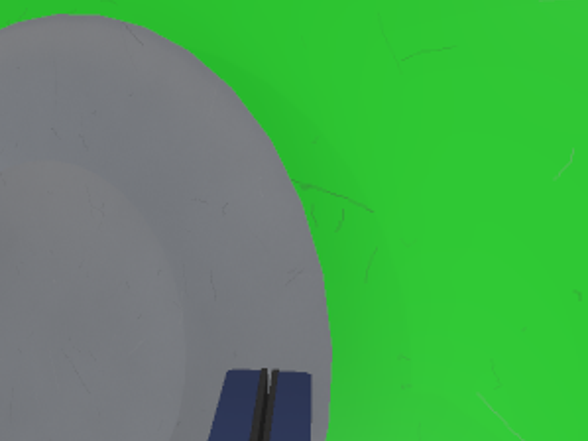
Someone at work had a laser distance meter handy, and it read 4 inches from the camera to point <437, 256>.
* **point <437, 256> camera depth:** 4 inches.
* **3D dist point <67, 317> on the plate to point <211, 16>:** 2.7 inches.
